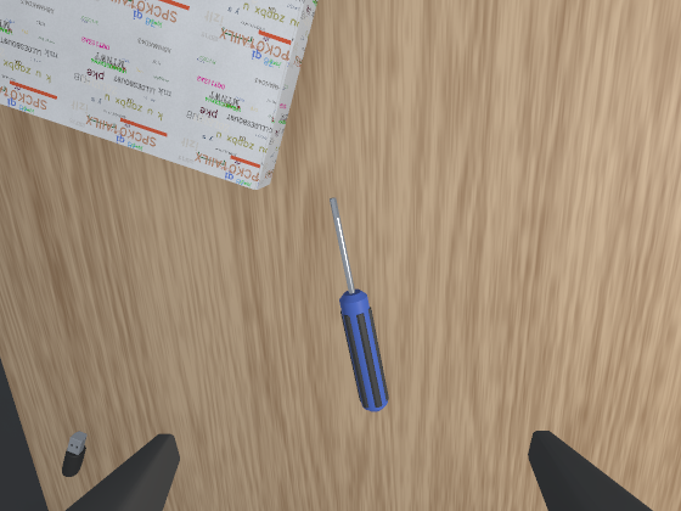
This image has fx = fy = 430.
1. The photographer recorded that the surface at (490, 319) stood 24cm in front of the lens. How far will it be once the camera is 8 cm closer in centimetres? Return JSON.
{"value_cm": 16}
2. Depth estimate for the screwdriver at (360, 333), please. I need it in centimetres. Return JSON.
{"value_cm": 23.3}
